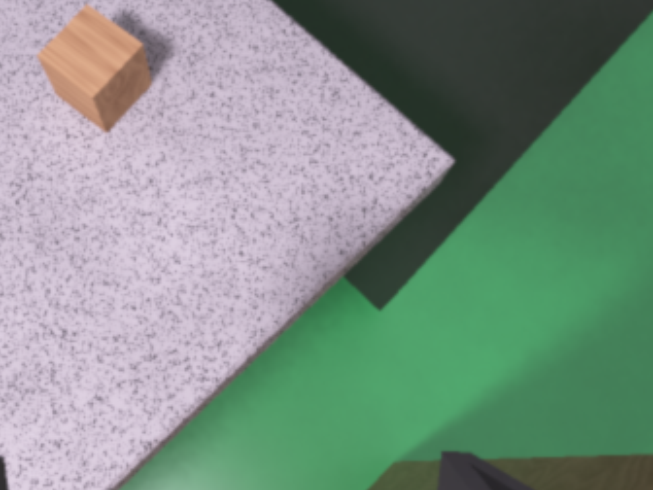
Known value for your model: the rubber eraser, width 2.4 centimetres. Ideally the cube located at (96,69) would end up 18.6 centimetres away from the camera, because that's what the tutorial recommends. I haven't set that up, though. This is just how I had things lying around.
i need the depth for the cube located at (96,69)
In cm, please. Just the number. 27.4
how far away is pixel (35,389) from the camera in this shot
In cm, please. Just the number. 26.2
